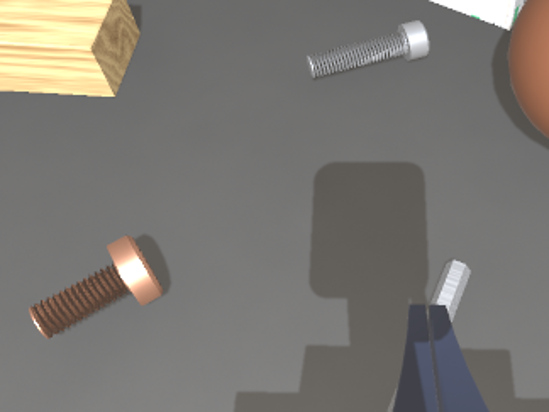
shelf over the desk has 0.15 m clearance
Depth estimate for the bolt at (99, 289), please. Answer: ~0.224 m
